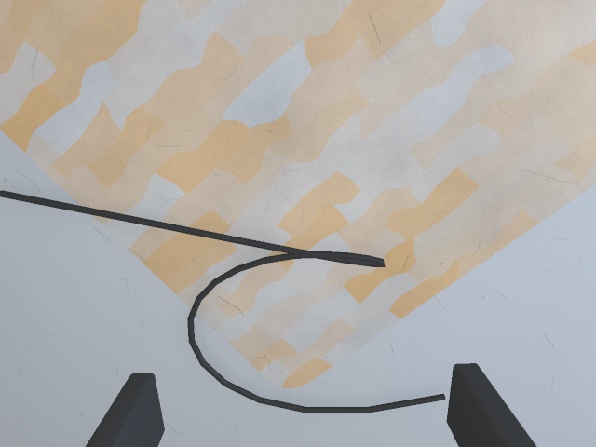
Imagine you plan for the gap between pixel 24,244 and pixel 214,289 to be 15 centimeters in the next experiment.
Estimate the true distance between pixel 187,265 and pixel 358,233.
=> 9 centimeters
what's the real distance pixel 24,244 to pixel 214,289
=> 9.9 centimeters
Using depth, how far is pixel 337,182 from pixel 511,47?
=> 9.5 centimeters
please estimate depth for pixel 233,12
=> 14.9 centimeters
